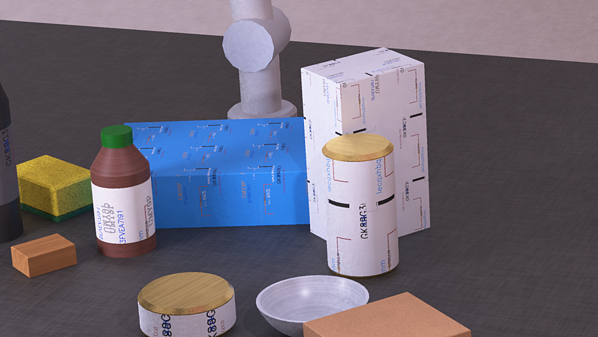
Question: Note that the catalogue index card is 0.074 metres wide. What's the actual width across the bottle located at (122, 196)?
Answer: Roughly 0.06 metres

